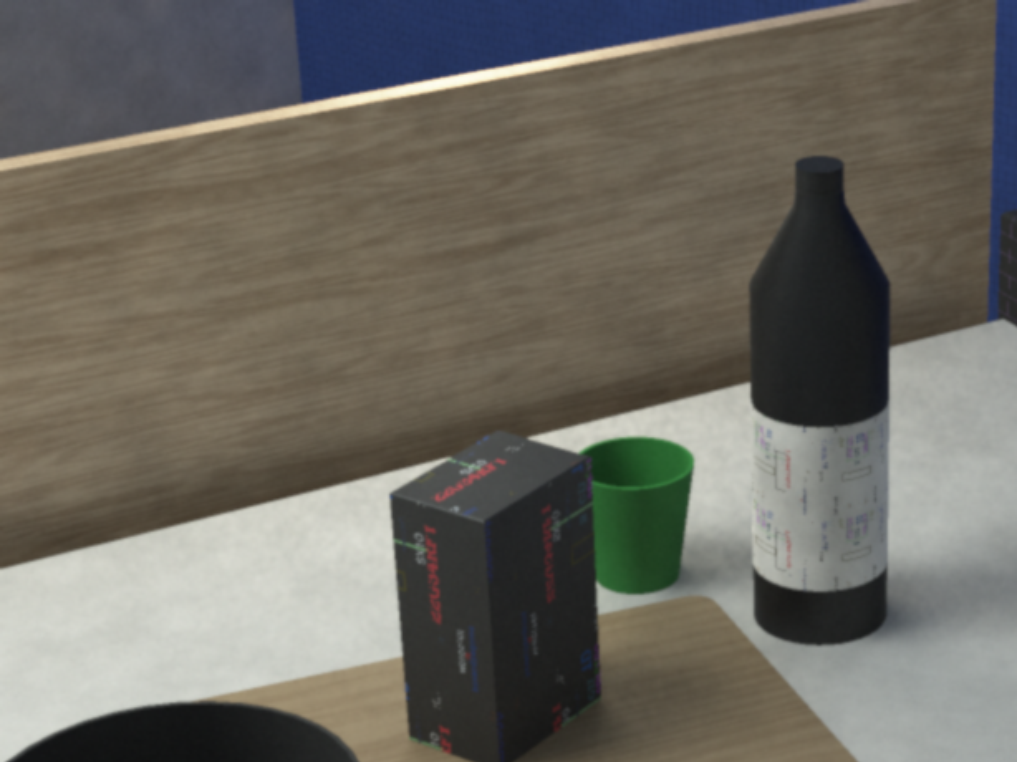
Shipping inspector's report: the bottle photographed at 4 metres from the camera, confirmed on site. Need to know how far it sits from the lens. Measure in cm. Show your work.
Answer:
Depth ~ 400.0 cm (given)
There's nothing to calculate: the depth is 400.0 cm.
